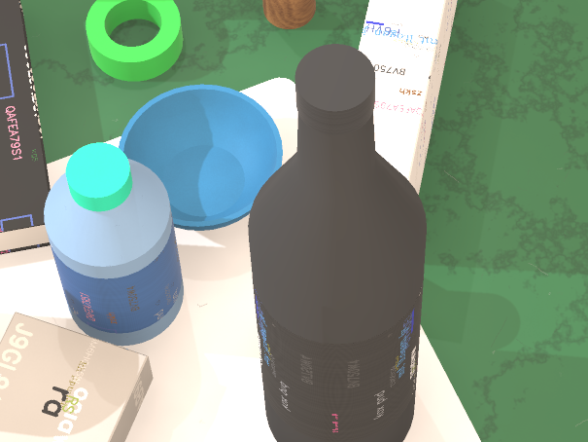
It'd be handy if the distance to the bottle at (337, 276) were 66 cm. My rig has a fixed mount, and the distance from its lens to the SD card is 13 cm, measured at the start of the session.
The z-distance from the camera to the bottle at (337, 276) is 80 cm.
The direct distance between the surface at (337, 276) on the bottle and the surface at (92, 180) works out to 16 cm.
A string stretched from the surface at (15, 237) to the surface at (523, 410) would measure 28 cm.
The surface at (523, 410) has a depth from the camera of 99 cm.
